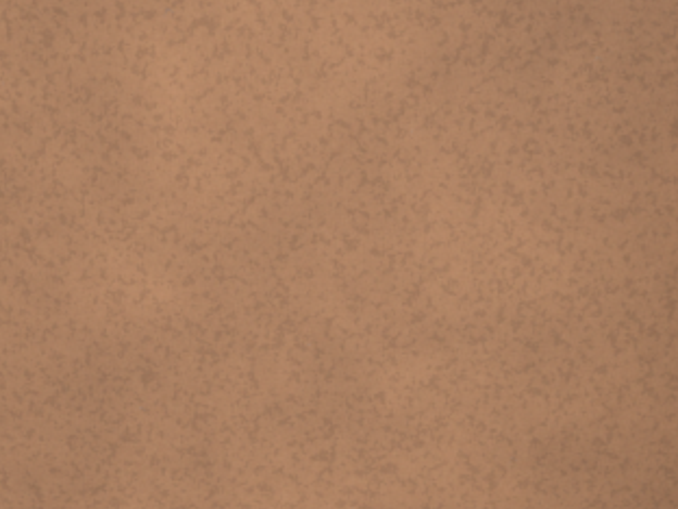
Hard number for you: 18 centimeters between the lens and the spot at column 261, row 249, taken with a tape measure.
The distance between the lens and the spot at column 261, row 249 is 18 centimeters.
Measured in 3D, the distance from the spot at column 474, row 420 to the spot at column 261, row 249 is 7 centimeters.
